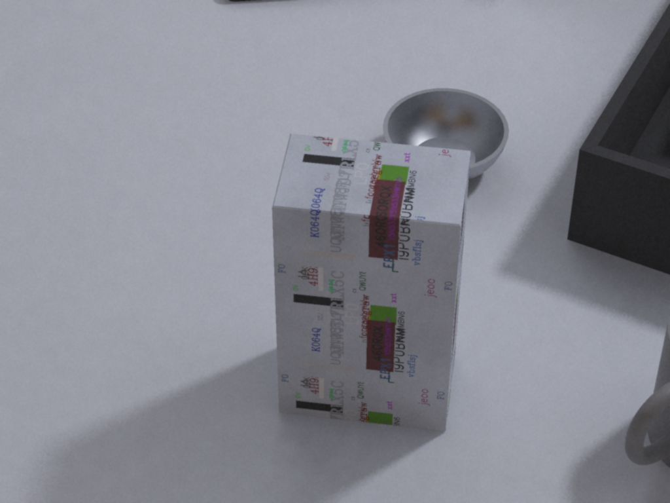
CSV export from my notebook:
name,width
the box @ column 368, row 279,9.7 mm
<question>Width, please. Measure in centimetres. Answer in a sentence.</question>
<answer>It looks closer to 9.7 cm, so I'd double-check that 9.7 mm.</answer>
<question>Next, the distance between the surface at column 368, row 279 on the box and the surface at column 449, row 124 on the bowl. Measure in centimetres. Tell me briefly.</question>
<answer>About 27.5 cm.</answer>
